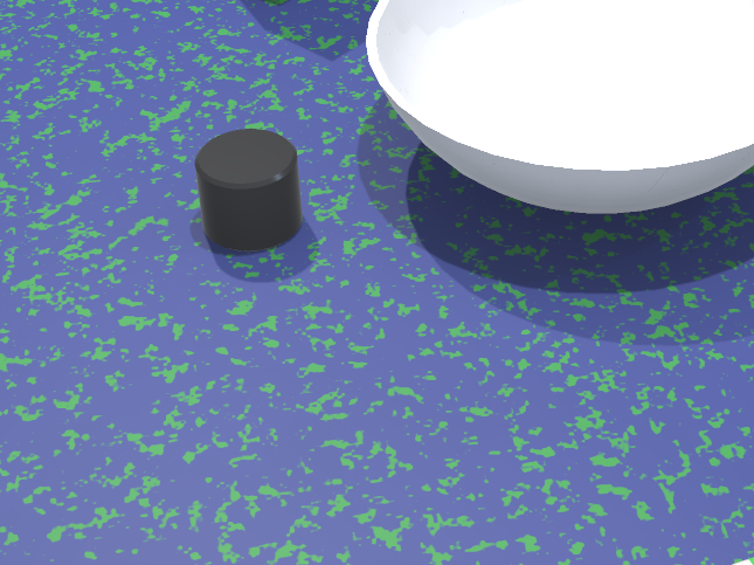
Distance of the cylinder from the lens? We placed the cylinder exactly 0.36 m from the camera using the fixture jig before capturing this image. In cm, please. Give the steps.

Depth = 36.0 cm, as given
So the depth is 36.0 cm.
